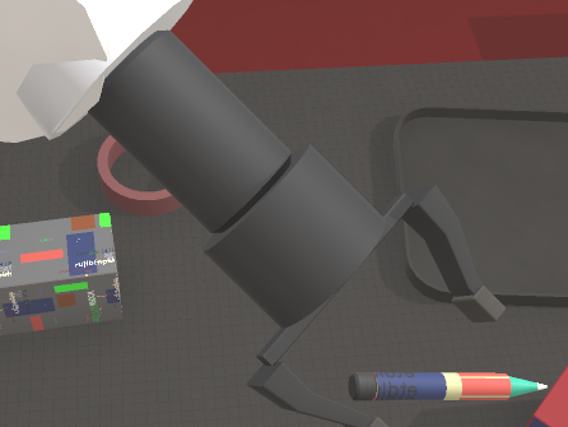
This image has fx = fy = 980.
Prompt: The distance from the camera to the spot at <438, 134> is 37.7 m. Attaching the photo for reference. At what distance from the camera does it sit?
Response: That 37.7 m doesn't fit this picture. I'd estimate 37.7 in.

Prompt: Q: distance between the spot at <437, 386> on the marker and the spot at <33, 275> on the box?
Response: 17.1 in

